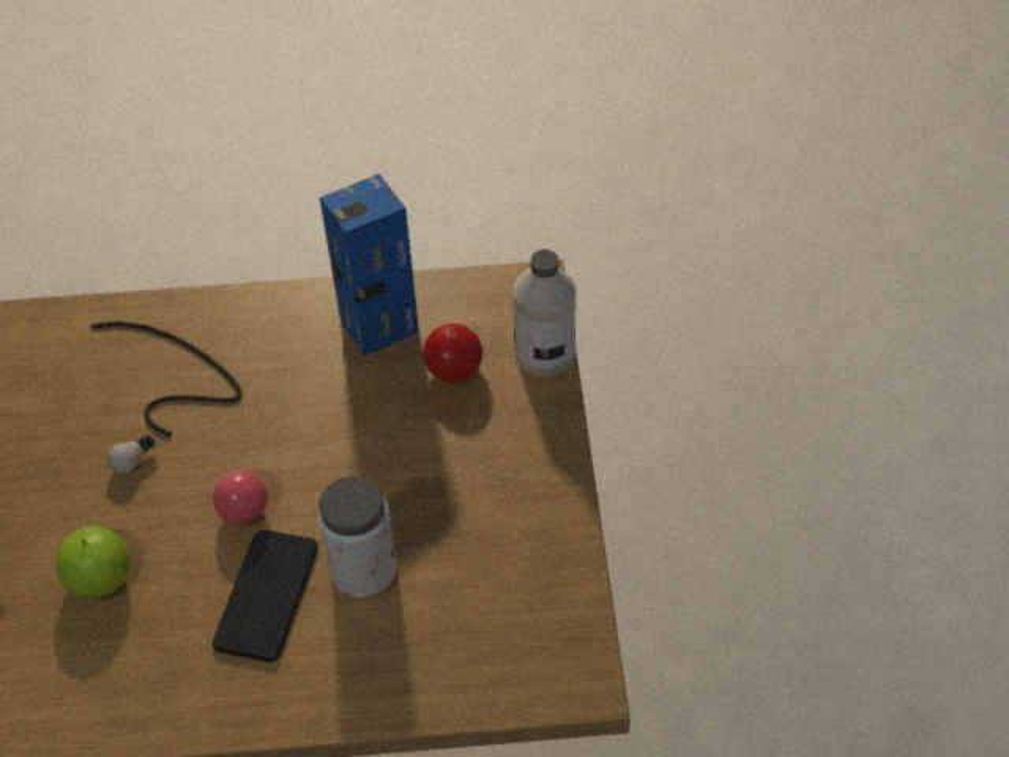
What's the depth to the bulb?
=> 150 cm
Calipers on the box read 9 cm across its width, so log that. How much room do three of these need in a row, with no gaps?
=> 27 cm
